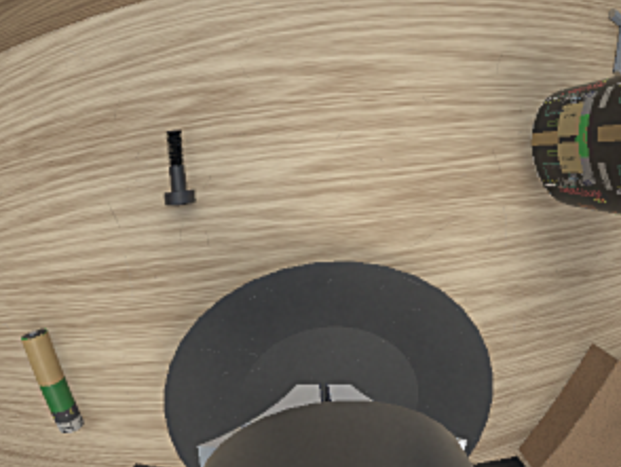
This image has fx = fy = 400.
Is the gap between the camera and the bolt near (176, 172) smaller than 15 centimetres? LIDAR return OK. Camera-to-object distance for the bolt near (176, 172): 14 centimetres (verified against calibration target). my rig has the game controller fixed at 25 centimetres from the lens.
yes
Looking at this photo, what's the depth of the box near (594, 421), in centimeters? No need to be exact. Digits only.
15
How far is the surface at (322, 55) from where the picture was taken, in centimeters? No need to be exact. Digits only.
14
